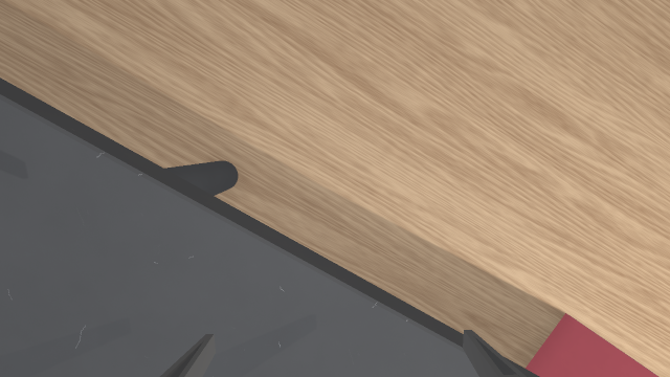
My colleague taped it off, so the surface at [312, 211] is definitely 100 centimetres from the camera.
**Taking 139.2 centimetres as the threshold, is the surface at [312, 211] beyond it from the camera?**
no

